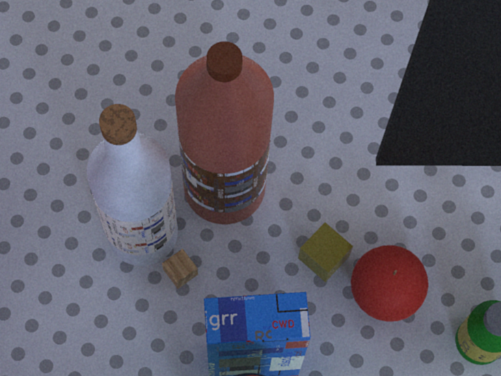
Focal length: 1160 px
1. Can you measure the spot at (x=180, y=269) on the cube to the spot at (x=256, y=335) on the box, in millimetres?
207
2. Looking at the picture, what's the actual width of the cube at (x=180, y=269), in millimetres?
28
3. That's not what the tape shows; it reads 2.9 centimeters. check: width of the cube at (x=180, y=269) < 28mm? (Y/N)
N
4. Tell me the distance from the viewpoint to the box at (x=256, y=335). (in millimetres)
1029
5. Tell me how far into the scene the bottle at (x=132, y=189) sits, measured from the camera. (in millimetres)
1056
